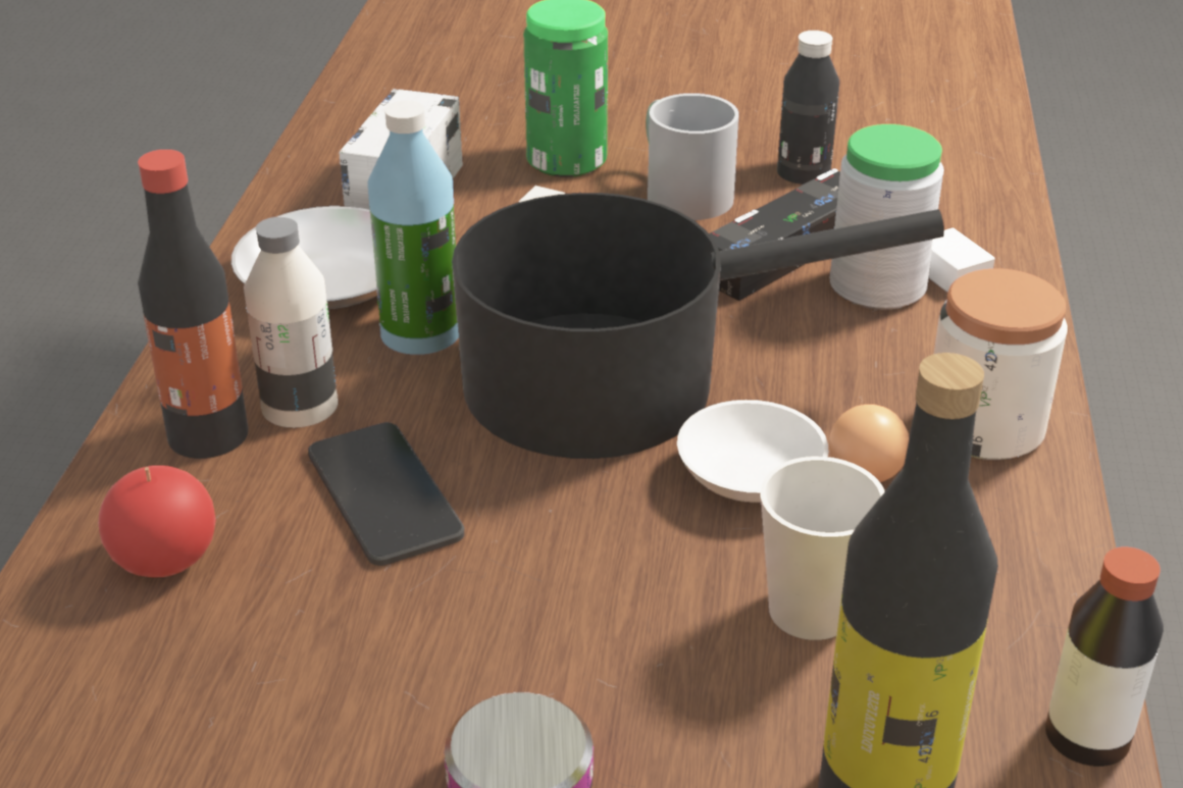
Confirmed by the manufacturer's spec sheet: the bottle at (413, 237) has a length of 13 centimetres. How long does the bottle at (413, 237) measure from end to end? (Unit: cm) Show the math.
True span = 13.0 cm (from the question)
No estimate is needed, so the answer is 13.0 cm.
